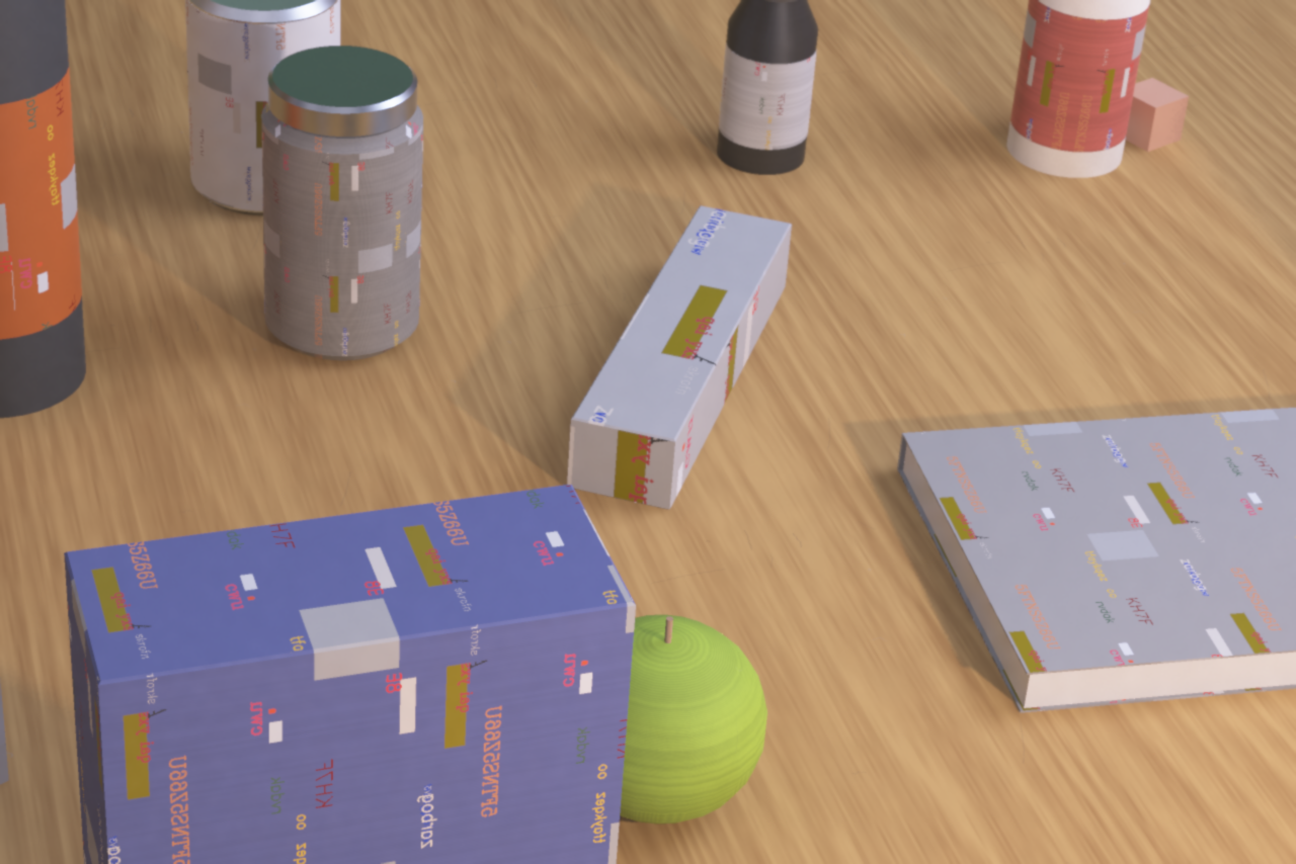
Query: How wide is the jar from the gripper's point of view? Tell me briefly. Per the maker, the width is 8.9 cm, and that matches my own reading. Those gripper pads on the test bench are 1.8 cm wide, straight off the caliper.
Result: The physical width of the jar comes out to 8.9 cm.
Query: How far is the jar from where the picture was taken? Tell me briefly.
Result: Measured from the camera, the jar is 153.4 cm away.
